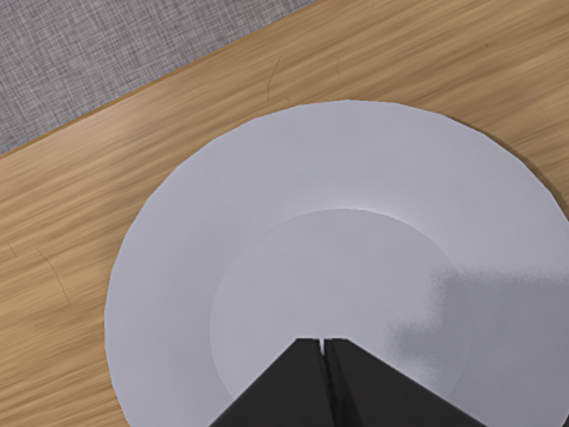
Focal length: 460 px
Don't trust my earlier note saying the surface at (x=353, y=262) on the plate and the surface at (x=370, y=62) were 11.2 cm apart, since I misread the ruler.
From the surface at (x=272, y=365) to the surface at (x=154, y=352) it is 12.1 cm.
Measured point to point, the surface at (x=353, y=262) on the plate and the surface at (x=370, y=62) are 8.1 cm apart.
